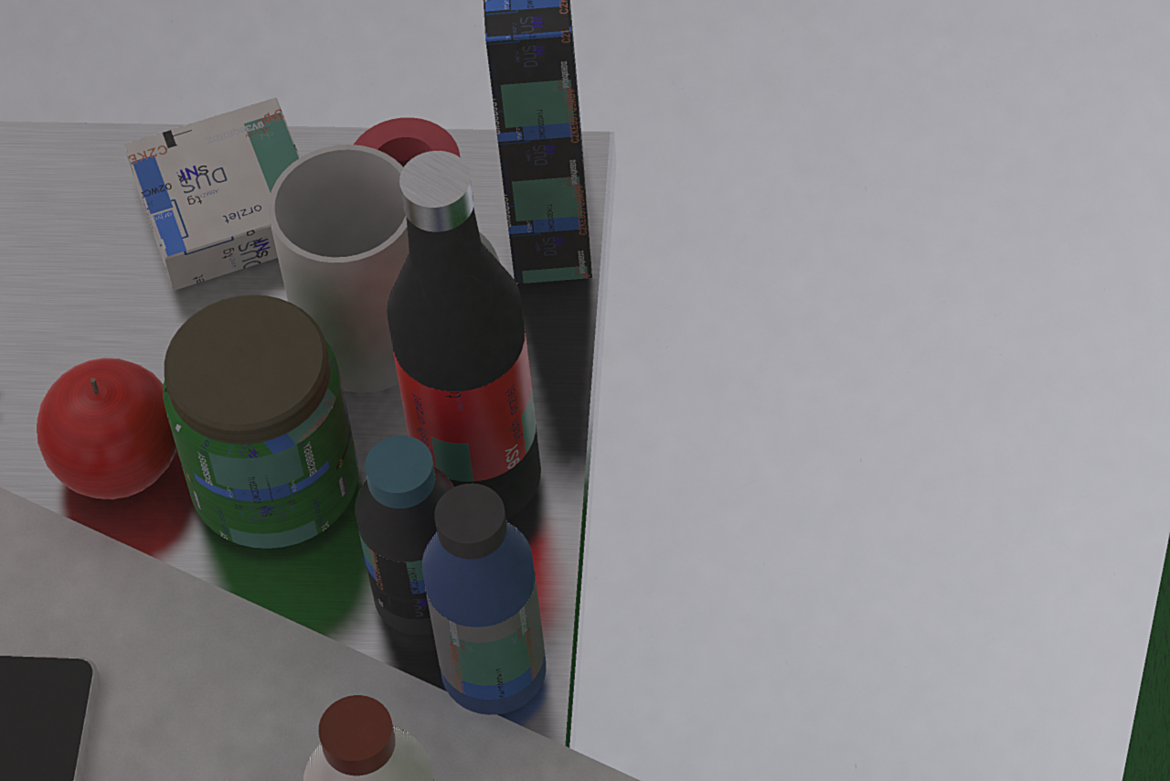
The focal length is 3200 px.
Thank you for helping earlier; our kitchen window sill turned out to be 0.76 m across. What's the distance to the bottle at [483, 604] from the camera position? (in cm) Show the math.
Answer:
Physical size ≈ 4.7 cm
Endpoints: (429, 606), (537, 591)
Apparent size = √((537 − 429)² + (606 − 591)²) = 109 px
Distance from the camera = focal length × physical size / apparent size = 3200 × 4.7 / 109 = 138.0 cm
